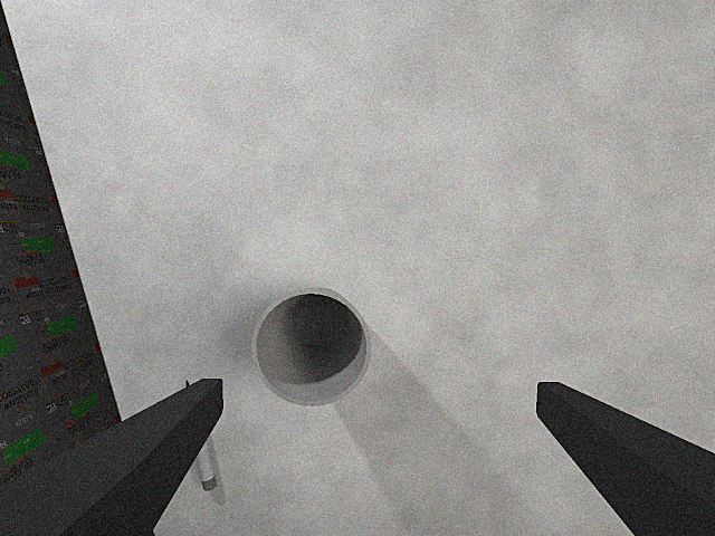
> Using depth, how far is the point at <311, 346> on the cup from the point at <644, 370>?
The distance is about 11 in.
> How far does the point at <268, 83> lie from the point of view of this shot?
Depth: 13.2 in.
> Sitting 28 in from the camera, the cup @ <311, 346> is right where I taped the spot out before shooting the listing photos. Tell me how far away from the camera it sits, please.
Depth: 28 in.
